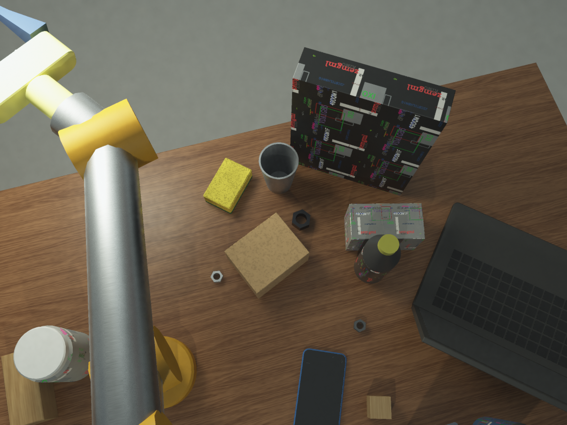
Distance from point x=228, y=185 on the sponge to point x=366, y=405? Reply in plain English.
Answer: In the real scene, point x=228, y=185 on the sponge and point x=366, y=405 are separated by 45.2 cm, point to point.
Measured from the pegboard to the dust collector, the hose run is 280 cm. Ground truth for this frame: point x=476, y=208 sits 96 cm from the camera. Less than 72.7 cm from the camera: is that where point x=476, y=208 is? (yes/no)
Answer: no
